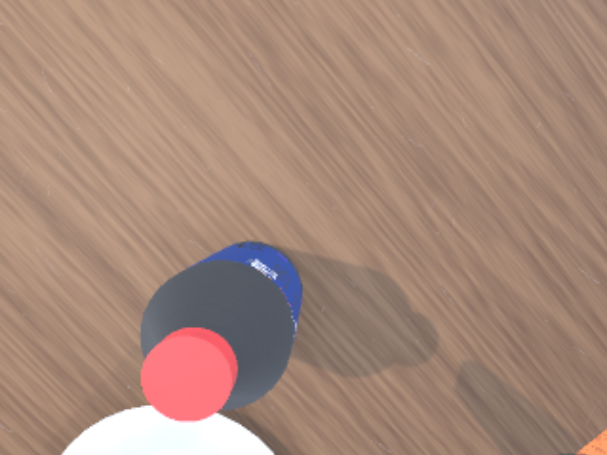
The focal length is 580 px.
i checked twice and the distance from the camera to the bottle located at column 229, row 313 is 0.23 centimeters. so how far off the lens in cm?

About 22.2 centimeters, going by the photo. Is 0.23 centimeters a typo?

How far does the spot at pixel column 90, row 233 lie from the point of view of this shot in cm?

37.5 centimeters

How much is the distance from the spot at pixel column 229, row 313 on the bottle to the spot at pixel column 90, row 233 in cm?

18.6 centimeters

